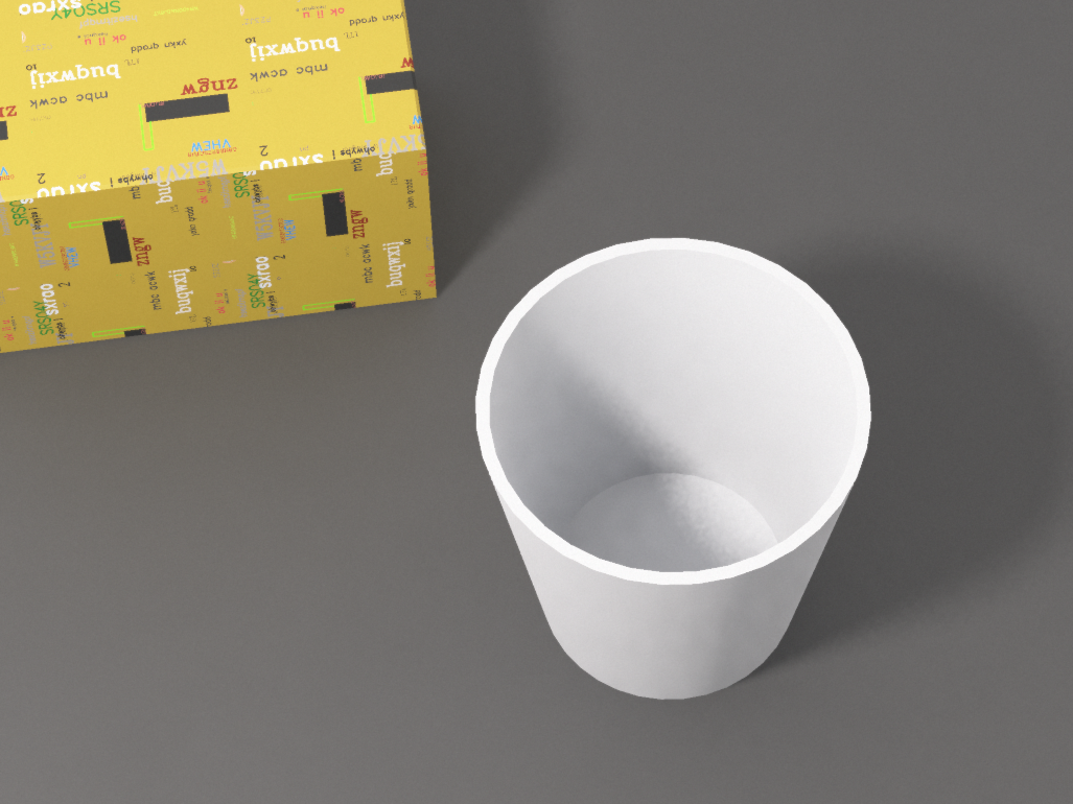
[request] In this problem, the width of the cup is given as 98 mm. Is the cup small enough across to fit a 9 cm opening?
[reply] no
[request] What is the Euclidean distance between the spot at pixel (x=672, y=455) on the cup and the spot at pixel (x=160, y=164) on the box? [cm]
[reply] roughly 16.2 cm
